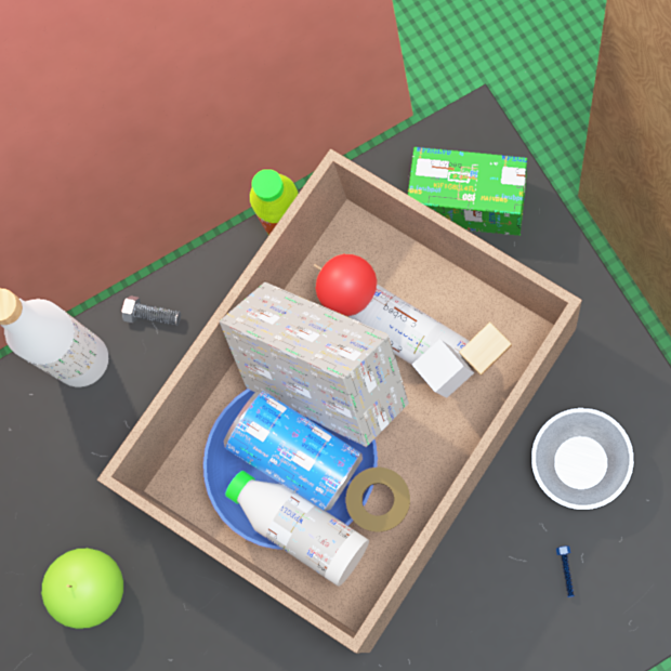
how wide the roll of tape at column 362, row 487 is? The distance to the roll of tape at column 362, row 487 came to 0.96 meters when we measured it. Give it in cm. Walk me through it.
Distance from the camera = 96.0 cm, as given
Endpoints: (346, 500), (409, 500)
Apparent span = 409 - 346 = 63 px
Focal length ~ 1310 px
Physical span = distance from the camera * apparent span / focal length = 96.0 * 63 / 1310 = 4.6 cm
